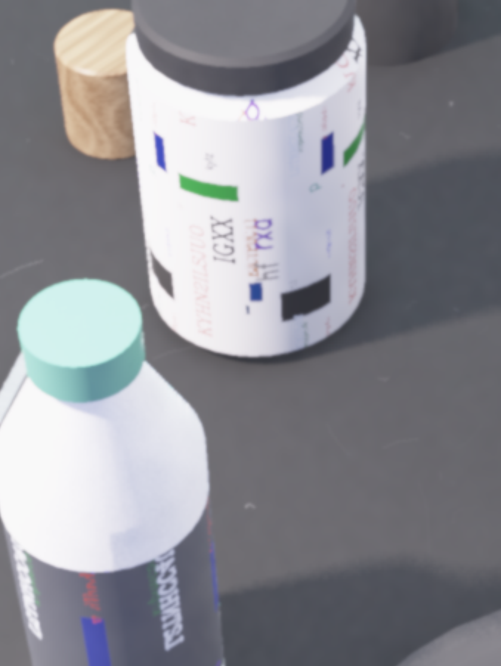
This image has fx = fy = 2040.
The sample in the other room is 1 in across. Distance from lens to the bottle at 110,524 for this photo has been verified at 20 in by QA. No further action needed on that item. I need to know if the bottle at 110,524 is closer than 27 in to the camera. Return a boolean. true
